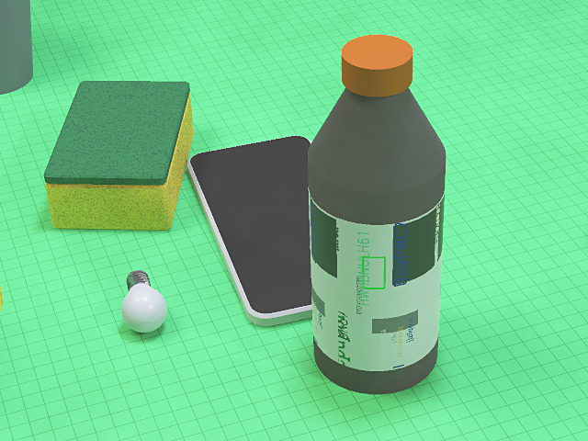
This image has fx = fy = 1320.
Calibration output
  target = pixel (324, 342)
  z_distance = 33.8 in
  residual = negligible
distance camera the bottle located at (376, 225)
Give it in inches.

30.7 in

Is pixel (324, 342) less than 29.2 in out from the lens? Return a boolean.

false

